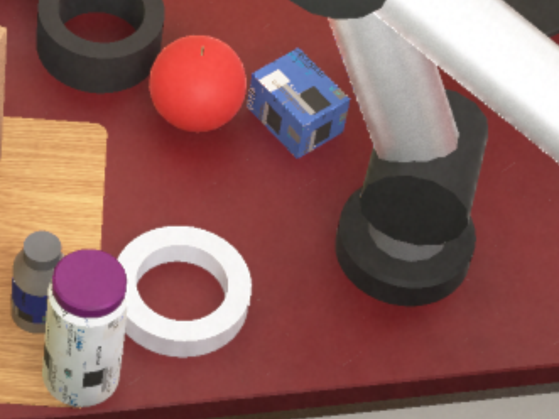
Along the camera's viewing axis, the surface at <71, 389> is 2 m out.
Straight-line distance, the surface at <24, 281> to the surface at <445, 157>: 0.3 m.
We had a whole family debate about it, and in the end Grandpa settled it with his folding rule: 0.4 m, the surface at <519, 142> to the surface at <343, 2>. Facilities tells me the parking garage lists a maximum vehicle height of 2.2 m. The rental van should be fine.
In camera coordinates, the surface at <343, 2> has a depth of 1.7 m.
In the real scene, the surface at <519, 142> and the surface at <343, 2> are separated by 0.4 m, point to point.
